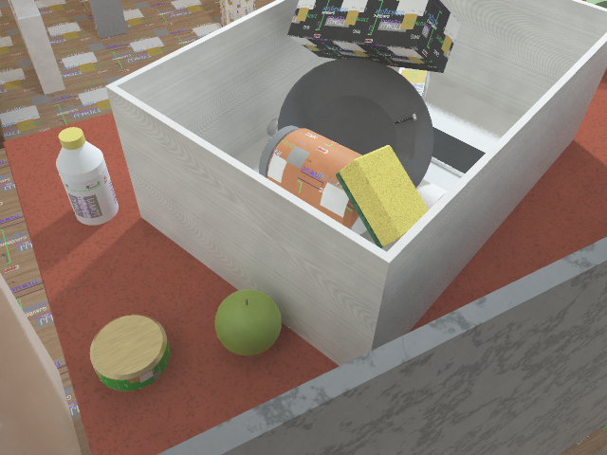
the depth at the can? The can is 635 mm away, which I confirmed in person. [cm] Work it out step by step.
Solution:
Distance = 63.5 cm (from the question)
No estimate is needed, so the answer is 63.5 cm.
